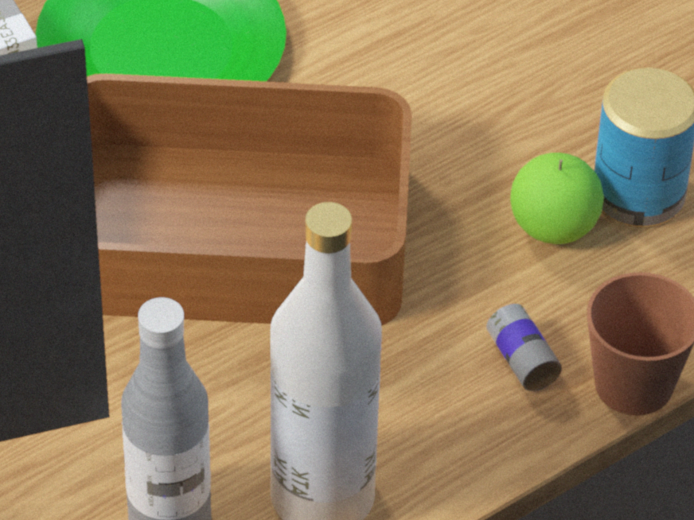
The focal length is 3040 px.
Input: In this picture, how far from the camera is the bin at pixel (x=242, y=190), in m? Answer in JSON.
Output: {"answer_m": 2.4}
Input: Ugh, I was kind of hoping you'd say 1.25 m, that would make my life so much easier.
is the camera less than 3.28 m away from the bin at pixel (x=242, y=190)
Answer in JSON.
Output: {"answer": true}
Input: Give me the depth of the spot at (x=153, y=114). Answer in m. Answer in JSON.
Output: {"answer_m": 2.4}
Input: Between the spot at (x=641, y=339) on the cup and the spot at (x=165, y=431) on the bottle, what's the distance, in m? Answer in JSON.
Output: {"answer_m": 0.41}
